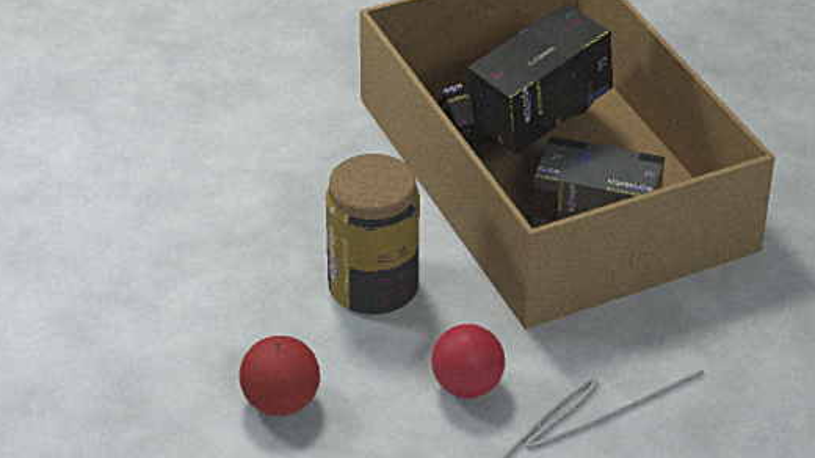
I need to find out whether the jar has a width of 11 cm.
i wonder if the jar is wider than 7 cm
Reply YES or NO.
YES.
